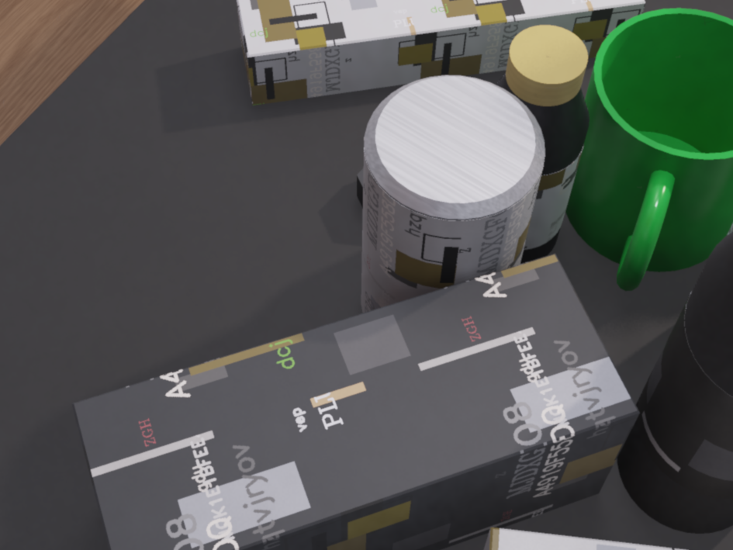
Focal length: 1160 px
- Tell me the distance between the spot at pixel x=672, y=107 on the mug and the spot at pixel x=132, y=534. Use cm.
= 32.6
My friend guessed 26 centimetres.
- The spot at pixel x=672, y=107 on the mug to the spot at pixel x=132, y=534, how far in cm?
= 32.6
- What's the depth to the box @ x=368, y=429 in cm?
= 40.4
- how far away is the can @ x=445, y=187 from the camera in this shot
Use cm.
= 40.8
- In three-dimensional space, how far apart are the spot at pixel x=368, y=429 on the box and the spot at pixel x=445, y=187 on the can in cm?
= 8.9
